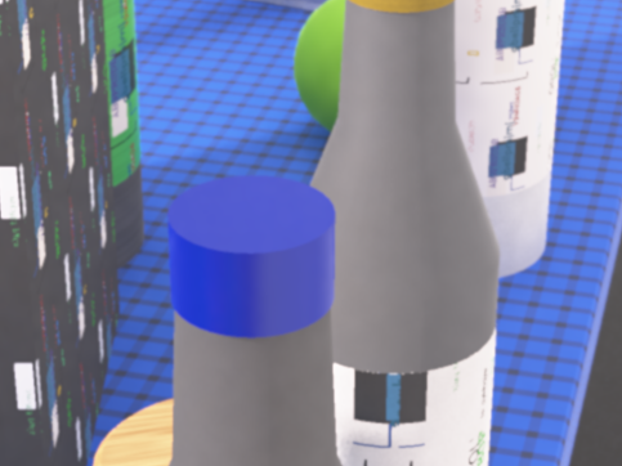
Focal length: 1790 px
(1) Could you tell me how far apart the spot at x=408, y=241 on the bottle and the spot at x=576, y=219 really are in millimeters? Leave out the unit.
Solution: 352
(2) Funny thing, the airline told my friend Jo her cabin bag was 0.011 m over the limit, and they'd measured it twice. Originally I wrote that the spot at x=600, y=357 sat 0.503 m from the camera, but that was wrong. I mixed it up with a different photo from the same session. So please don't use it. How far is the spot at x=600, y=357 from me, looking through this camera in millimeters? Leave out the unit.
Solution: 2084
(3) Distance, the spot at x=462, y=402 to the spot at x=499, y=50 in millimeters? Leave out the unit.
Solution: 247
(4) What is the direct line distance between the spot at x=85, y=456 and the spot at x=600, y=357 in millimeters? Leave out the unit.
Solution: 1506
